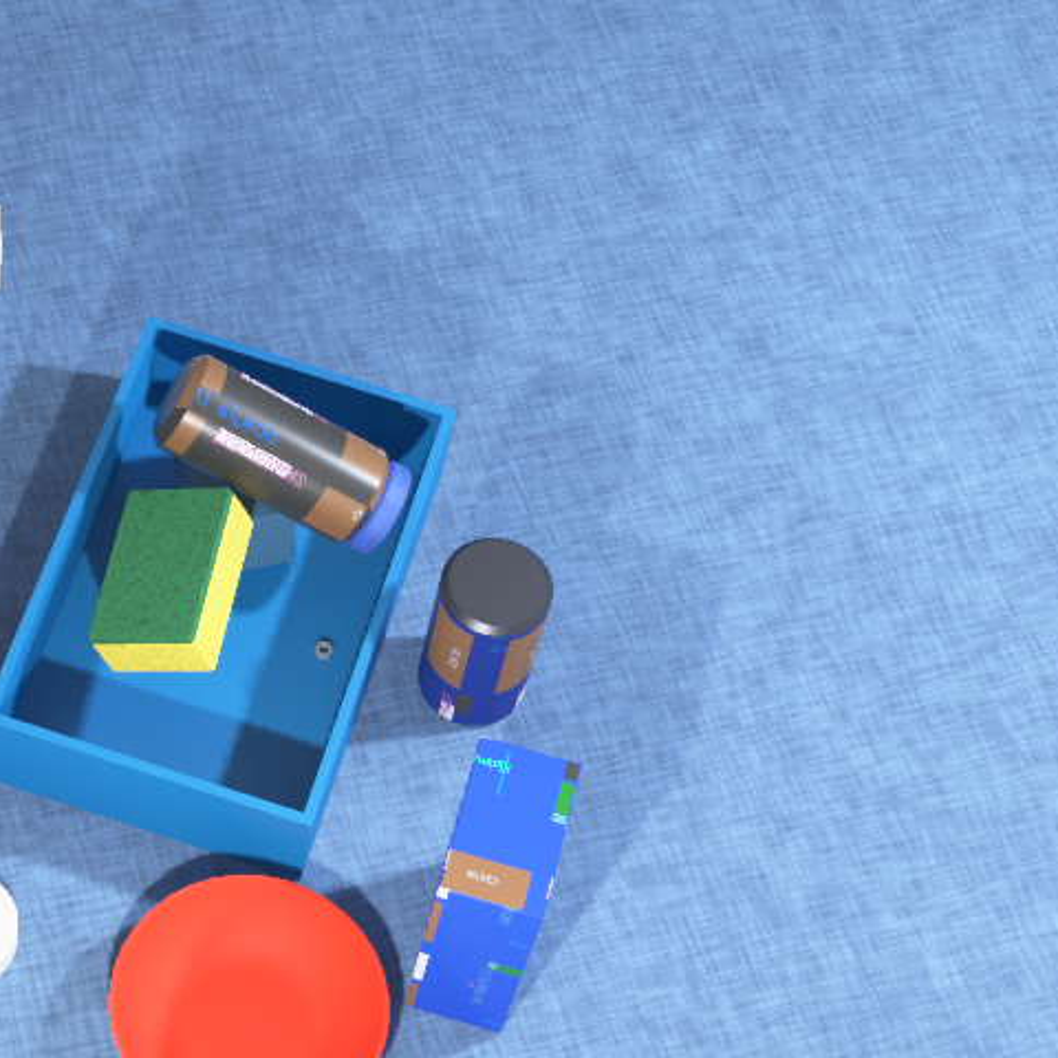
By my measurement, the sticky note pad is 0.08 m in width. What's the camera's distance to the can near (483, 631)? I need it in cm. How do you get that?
Physical span ≈ 6.4 cm
Edges: (430, 618), (537, 645)
Apparent span = sqrt((537 - 430)^2 + (645 - 618)^2) = 110 px
Focal length ≈ 3140 px
Depth = focal length * physical span / apparent span = 3140 * 6.4 / 110 = 182.7 cm
